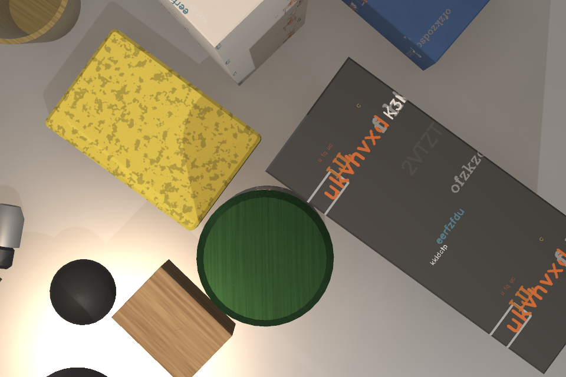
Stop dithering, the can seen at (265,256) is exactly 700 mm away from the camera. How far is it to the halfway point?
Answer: It works out to 350 mm.
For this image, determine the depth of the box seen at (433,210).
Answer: 587 mm from the camera.
